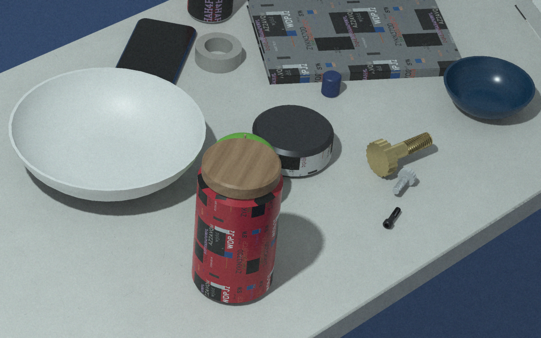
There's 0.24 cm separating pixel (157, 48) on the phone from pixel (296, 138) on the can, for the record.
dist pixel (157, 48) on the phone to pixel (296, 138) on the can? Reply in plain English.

Roughly 0.24 m. The 0.24 cm figure must have the wrong number or unit.

